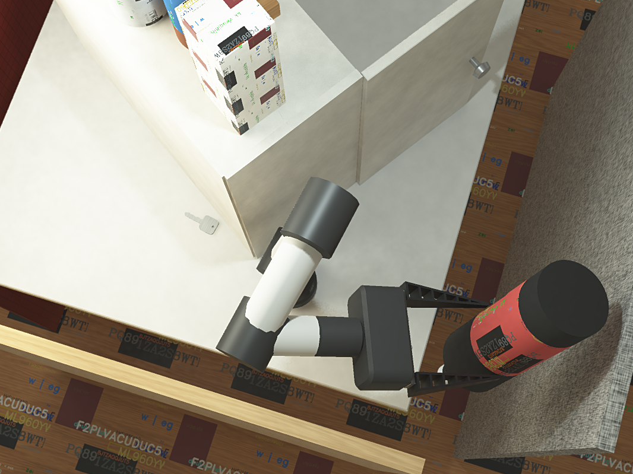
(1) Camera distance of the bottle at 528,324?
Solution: 98.1 cm
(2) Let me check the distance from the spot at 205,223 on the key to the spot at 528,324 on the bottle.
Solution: 65.7 cm
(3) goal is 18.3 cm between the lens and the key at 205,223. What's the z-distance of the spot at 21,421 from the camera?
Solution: 220.7 cm
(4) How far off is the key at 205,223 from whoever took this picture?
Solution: 147.9 cm
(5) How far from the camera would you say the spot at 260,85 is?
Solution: 98.9 cm
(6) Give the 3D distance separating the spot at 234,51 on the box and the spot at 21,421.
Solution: 160.2 cm
